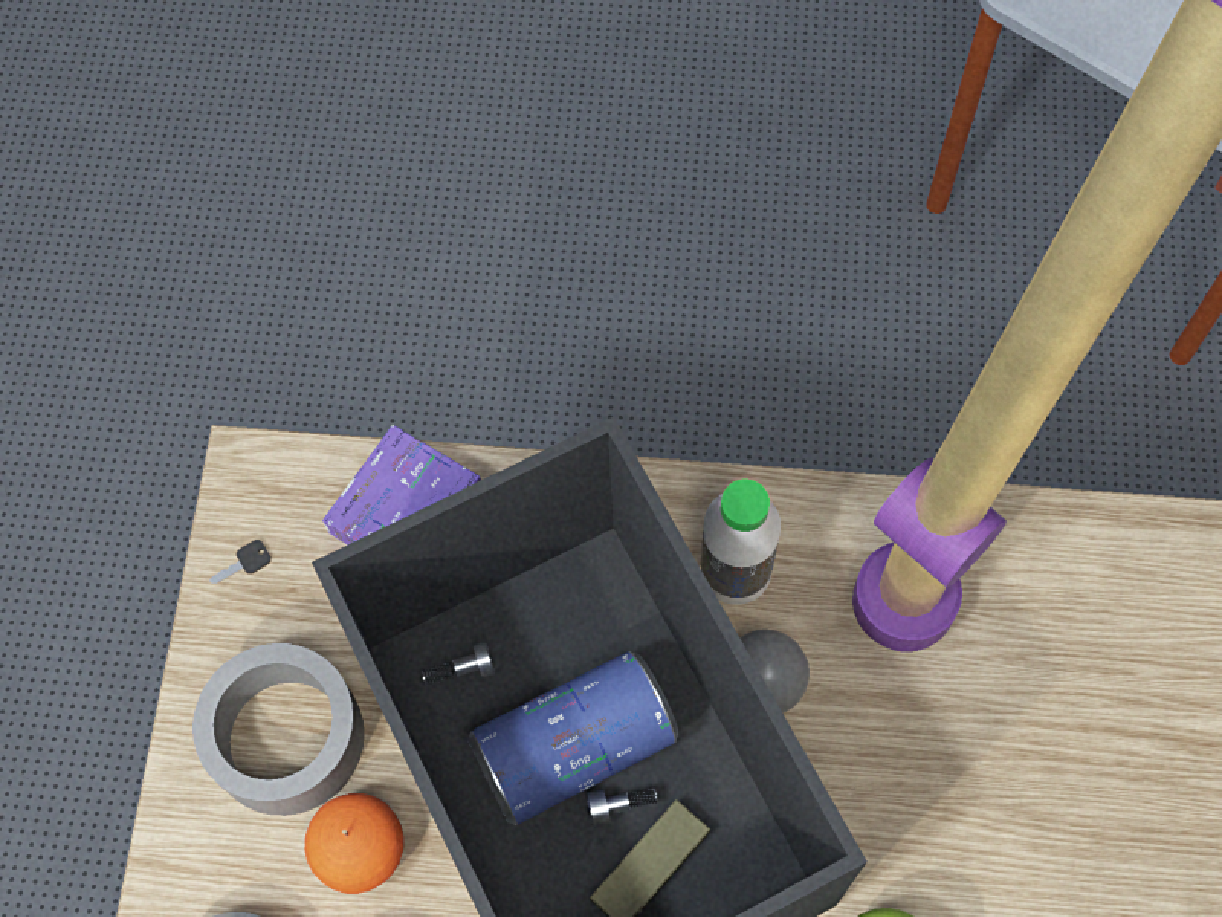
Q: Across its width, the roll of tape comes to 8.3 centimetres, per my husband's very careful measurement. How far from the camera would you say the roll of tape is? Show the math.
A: Actual span = 8.3 cm, as given
Endpoints: (219, 668), (340, 789)
Apparent span = √((340 - 219)² + (789 - 668)²) = 171 px
Focal length ≈ 1720 px
Depth = focal length × actual span / apparent span = 1720 × 8.3 / 171 = 83.5 cm
